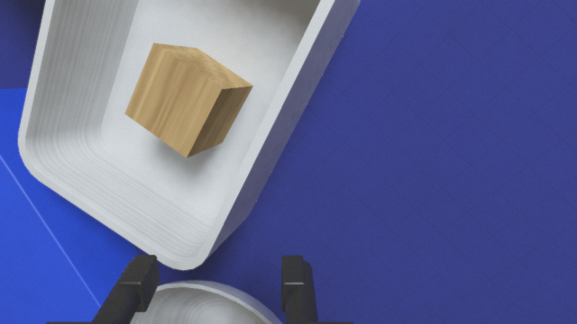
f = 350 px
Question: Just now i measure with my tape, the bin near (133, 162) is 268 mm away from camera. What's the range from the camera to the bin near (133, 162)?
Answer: 268 mm

